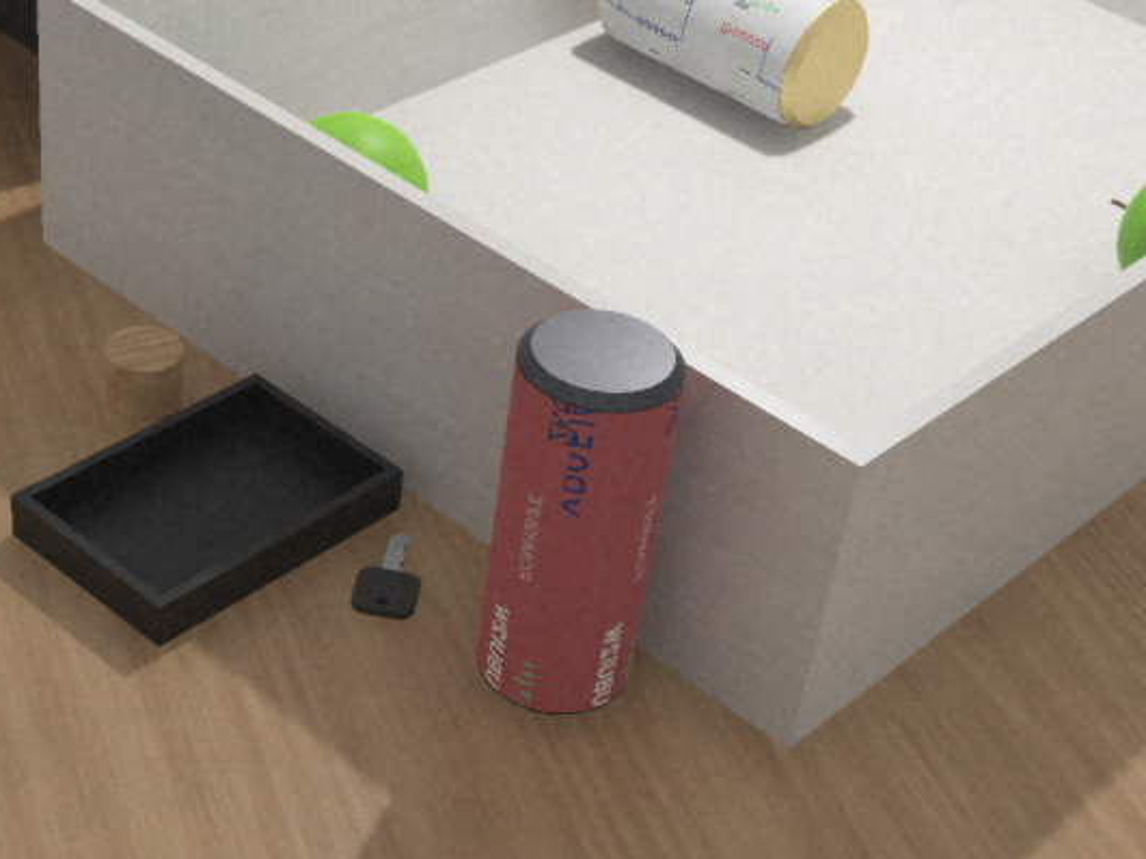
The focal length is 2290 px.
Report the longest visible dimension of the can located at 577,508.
138mm

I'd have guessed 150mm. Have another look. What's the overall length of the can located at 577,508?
138mm

